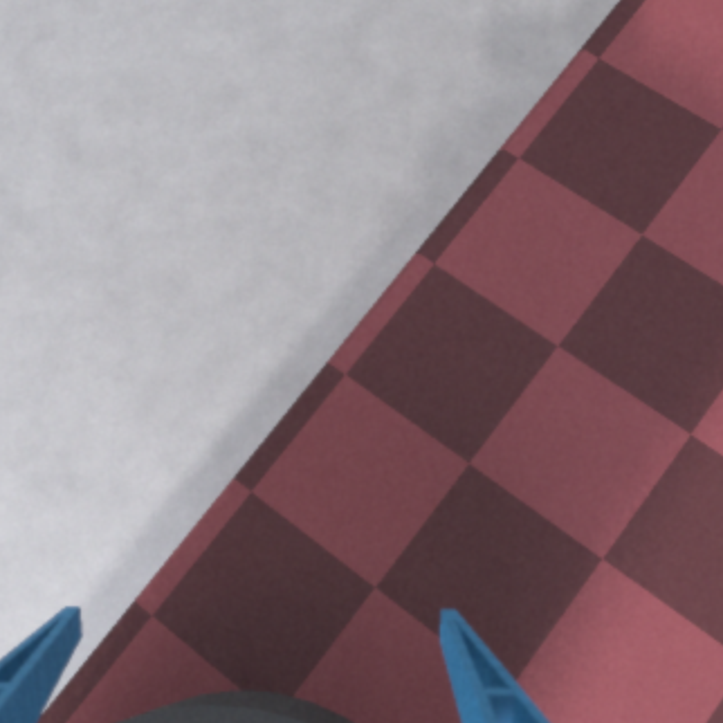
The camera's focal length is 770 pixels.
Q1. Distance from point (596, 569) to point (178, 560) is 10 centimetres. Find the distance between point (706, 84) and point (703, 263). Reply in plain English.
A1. Straight line: 5 centimetres.

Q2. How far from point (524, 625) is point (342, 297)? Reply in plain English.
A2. It comes to 96 centimetres.

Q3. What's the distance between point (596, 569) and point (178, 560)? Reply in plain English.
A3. Straight line: 10 centimetres.

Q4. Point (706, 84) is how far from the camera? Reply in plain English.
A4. The depth is 23 centimetres.

